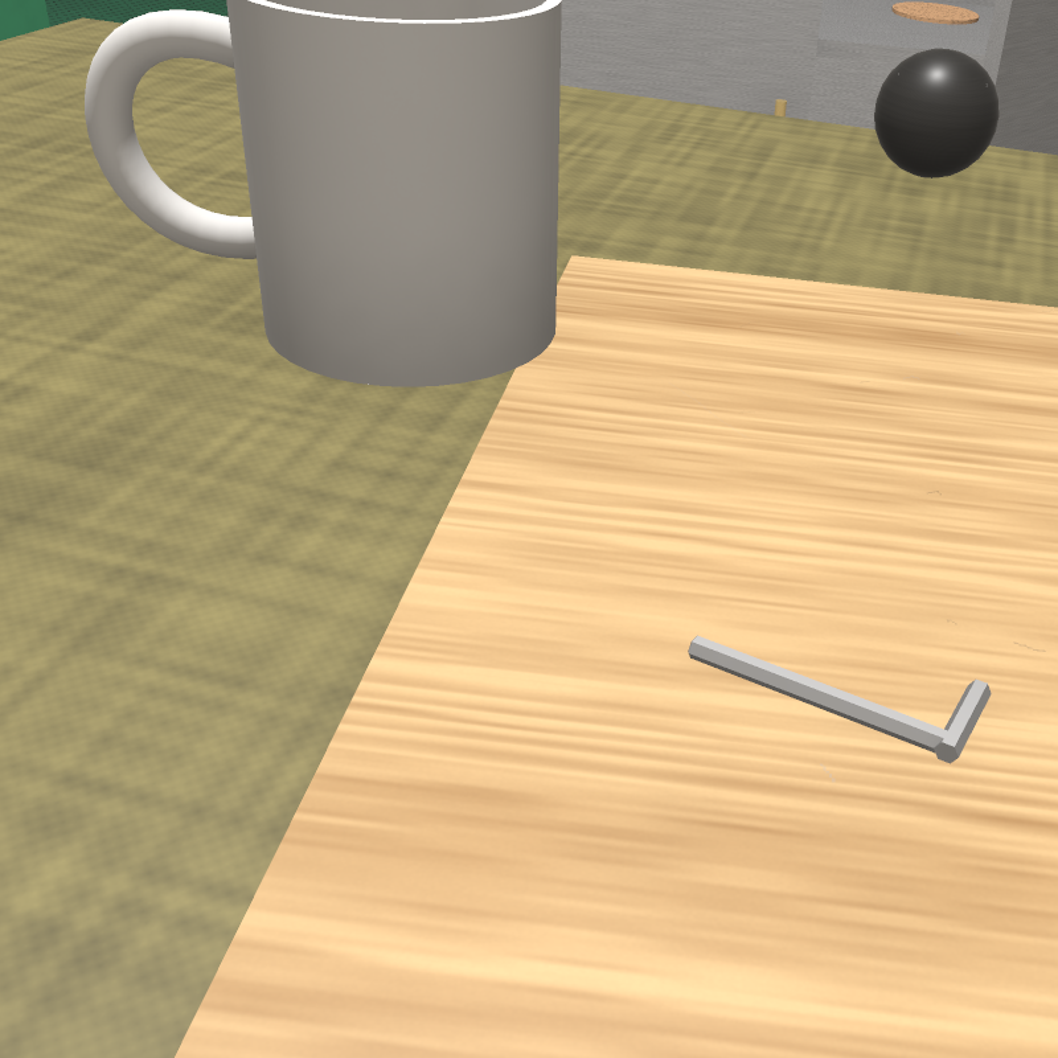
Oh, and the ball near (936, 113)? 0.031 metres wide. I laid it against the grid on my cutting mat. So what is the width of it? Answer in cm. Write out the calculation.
Actual size ≈ 3.1 cm (your figure)
So the width is 3.1 cm.
